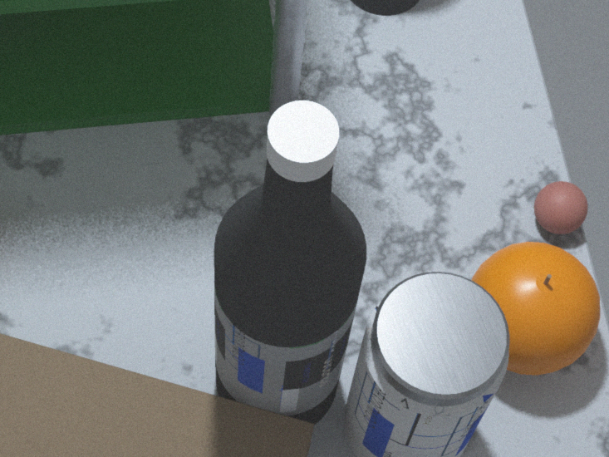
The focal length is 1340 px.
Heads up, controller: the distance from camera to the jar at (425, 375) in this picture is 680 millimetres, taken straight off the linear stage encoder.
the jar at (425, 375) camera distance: 680 millimetres
